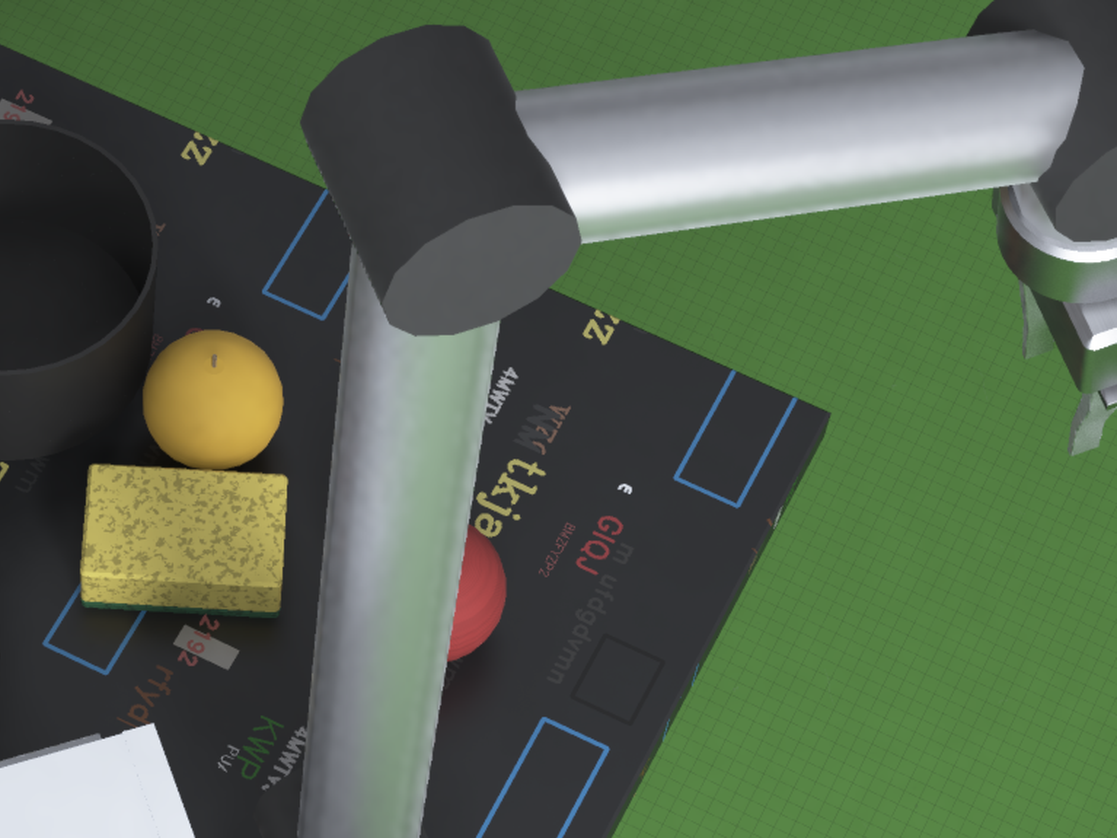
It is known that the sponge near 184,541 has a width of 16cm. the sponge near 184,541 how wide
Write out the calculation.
Real span = 16.0 cm (from the question)
So the width is 16.0 cm.
